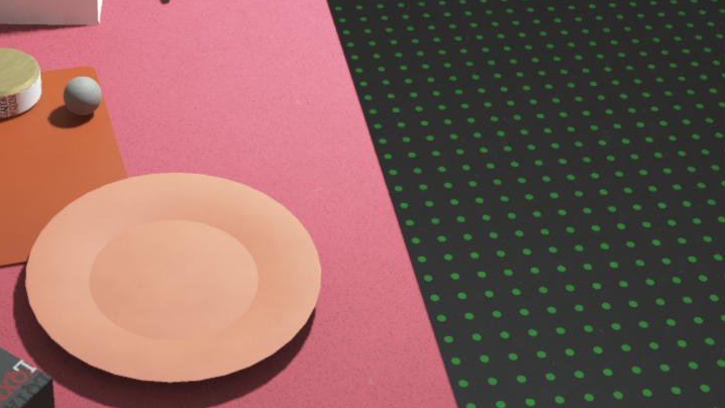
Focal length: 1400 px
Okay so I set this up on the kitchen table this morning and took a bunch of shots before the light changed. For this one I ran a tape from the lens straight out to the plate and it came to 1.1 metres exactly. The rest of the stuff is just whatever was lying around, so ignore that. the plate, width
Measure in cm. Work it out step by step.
Distance ≈ 110.0 cm (given)
Opposite edges: (26, 277), (320, 277)
Size in the image = 320 - 26 = 294 px
Actual size = distance × size in the image / focal length = 110.0 × 294 / 1400 = 23.1 cm
